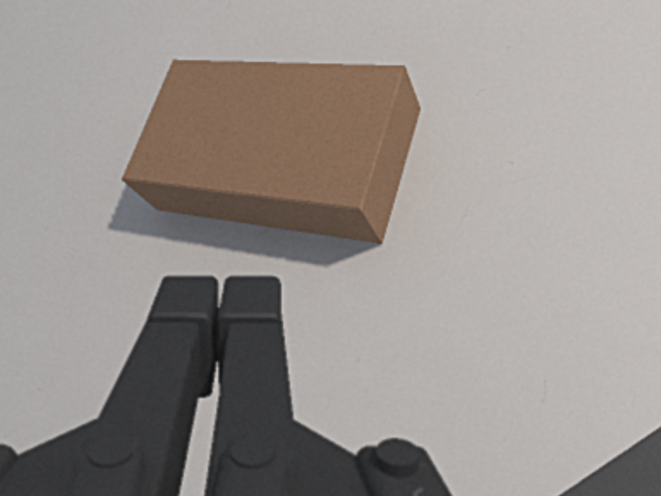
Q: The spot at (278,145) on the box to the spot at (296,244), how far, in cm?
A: Around 4.3 cm.
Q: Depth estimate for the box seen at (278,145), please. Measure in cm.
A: Somewhere near 27.9 cm.
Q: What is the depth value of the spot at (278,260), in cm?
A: It's about 29.5 cm away.
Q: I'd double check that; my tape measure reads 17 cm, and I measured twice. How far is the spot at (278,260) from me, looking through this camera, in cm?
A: 17 cm from the camera.
